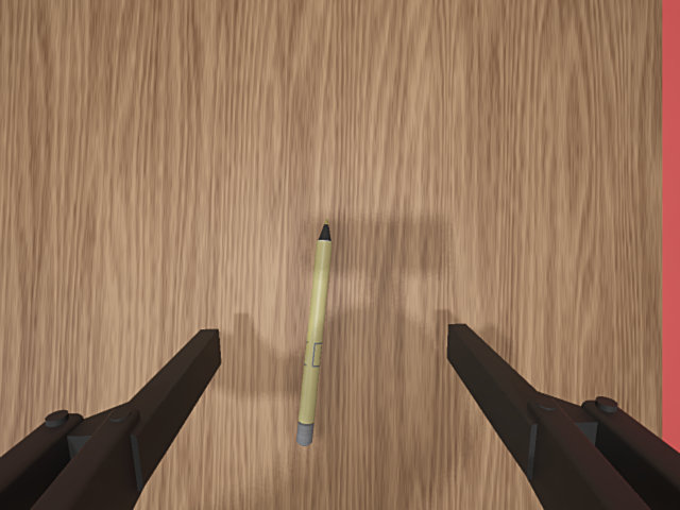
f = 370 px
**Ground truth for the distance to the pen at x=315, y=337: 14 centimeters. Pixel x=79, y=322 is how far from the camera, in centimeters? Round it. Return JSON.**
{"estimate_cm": 15}

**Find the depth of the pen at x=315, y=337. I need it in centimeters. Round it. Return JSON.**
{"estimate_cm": 14}

